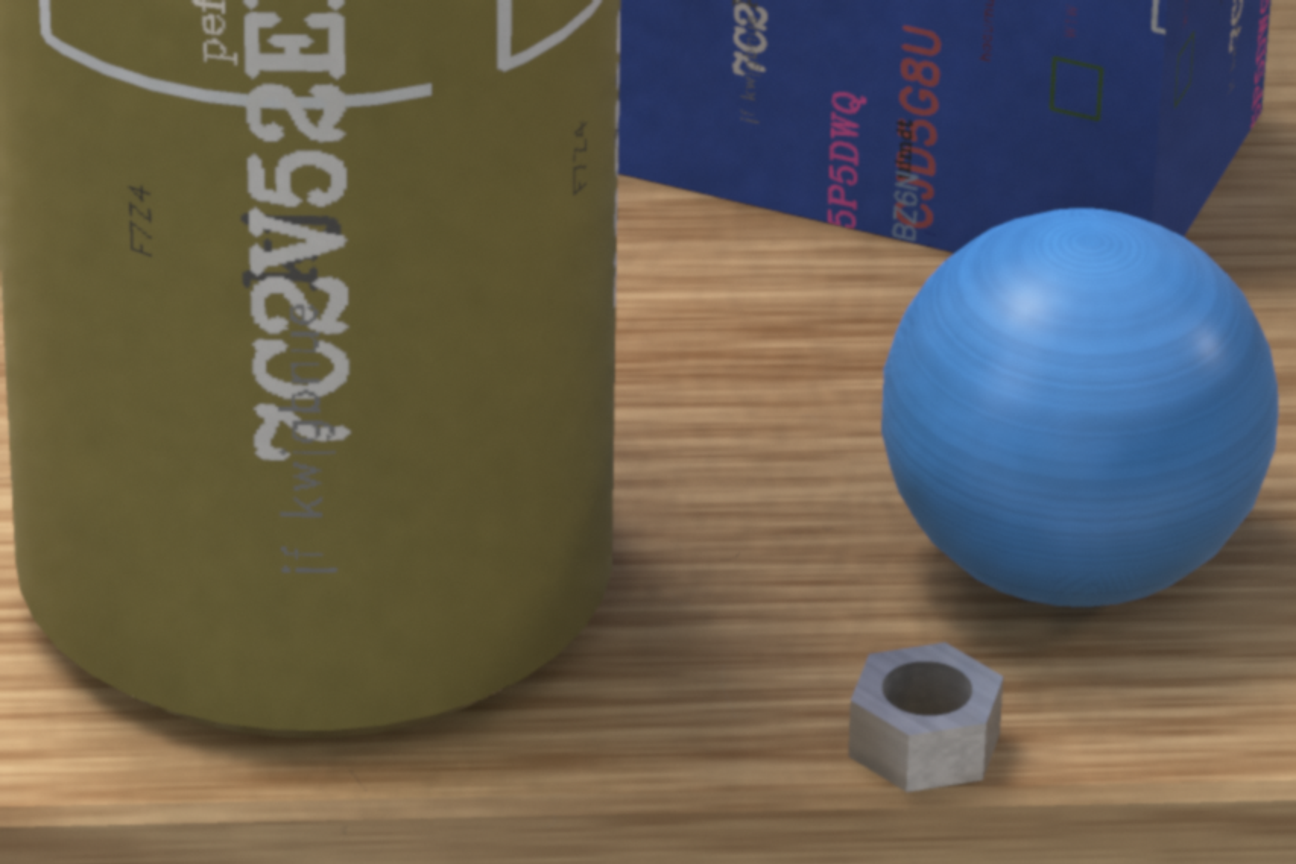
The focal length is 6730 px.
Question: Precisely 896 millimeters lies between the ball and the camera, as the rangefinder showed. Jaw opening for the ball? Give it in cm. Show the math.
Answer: Distance = 89.6 cm, as given
Edges: (884, 399), (1277, 415)
Size in pixels = √((1277 - 884)² + (415 - 399)²) = 393 px
True size = distance · size in pixels / focal length = 89.6 · 393 / 6730 = 5.2 cm
